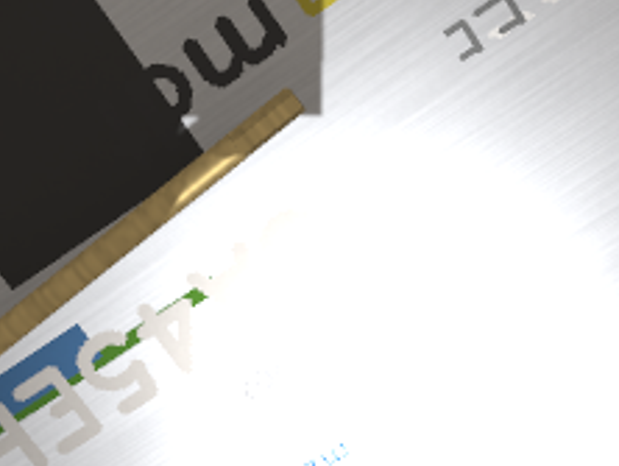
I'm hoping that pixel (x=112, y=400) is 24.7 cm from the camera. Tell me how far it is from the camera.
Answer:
around 17.7 cm
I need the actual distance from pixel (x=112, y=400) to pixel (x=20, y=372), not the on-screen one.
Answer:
around 1.4 cm
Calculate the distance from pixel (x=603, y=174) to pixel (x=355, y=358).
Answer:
around 4.3 cm
